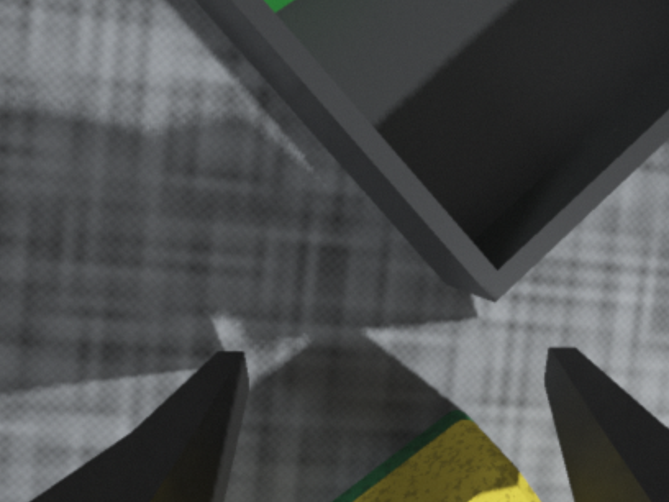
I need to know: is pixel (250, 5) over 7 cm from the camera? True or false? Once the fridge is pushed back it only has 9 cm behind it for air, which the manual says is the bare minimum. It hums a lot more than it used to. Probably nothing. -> true
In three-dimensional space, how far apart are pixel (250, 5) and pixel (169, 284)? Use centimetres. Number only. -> 6
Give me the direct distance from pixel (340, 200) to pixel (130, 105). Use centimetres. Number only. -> 5
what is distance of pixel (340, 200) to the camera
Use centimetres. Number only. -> 13
